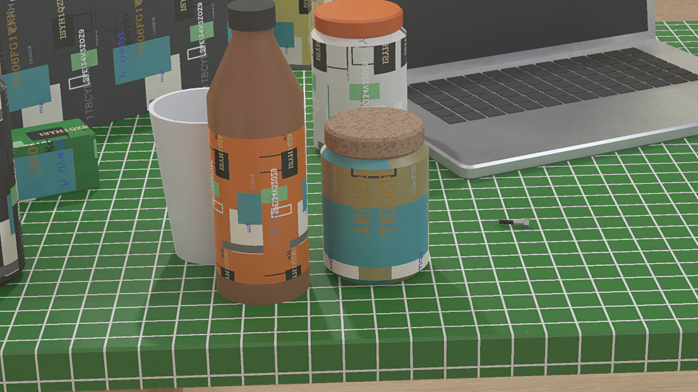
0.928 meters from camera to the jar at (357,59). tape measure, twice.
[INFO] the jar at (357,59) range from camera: 0.928 meters
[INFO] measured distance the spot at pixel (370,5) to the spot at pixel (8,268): 0.294 meters
